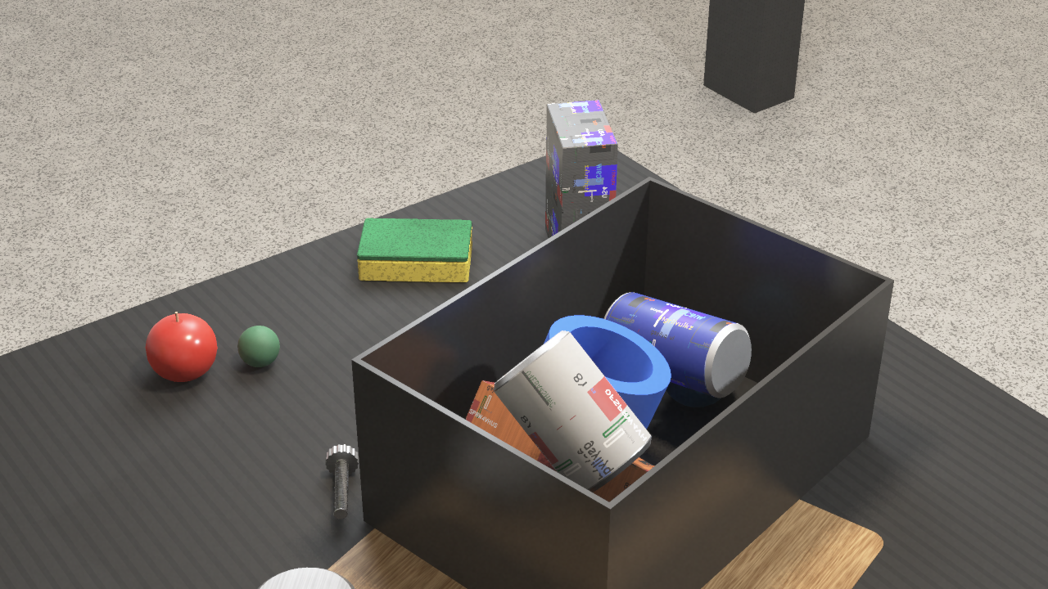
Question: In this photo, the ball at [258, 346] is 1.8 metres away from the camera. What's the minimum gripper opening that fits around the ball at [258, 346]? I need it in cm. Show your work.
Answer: Depth = 180.0 cm (from the question)
Edges: (237, 346), (279, 346)
Size in pixels = 279 - 237 = 42 px
Focal length ≈ 1580 px
Actual size = depth * size in pixels / focal length = 180.0 * 42 / 1580 = 4.8 cm
